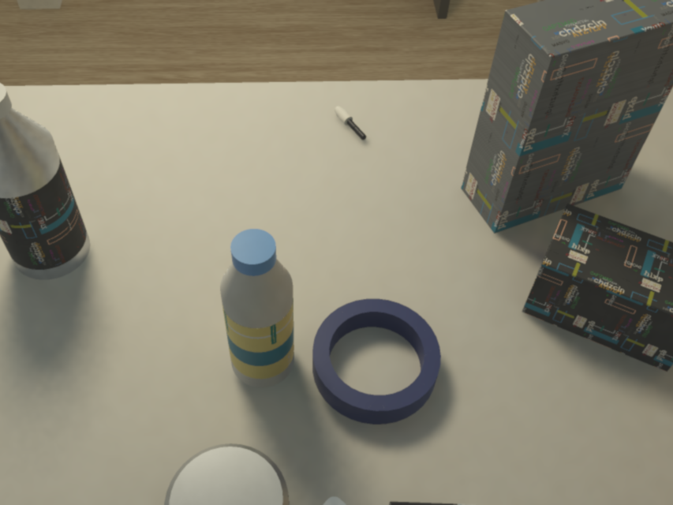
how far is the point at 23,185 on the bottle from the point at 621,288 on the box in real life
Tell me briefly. They're about 46.7 cm apart.
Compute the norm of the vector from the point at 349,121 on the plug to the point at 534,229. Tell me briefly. About 22.1 cm apart.
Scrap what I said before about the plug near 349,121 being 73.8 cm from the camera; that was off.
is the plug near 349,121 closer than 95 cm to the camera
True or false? True.
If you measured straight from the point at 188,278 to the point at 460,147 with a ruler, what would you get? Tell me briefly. About 31.2 cm.
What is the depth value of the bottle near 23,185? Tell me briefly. Looks like 56.1 cm.
